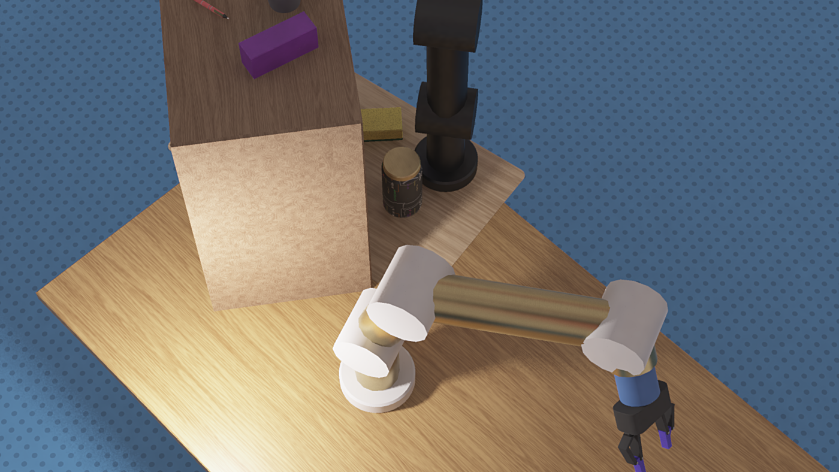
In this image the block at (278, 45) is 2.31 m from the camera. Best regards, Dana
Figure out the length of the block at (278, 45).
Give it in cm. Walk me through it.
Distance = 231.0 cm (given)
Edge pixels: (242, 63), (315, 27)
Size in the image = sqrt((315 - 242)^2 + (63 - 27)^2) = 81 px
Focal length ≈ 1420 px
Physical size = distance * size in the image / focal length = 231.0 * 81 / 1420 = 13.2 cm
